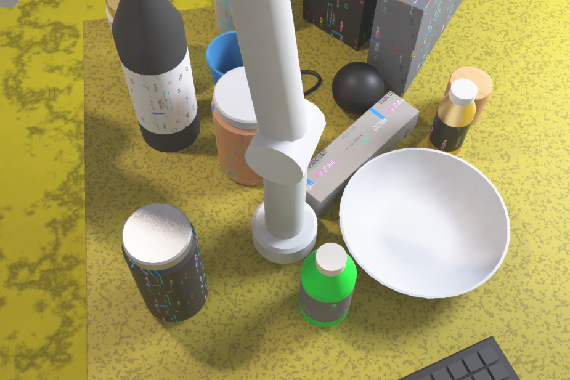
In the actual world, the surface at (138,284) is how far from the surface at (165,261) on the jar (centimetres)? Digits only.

7.3

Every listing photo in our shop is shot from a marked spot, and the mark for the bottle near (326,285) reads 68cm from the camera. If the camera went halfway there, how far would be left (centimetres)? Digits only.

34

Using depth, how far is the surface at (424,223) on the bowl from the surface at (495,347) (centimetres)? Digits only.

16.4

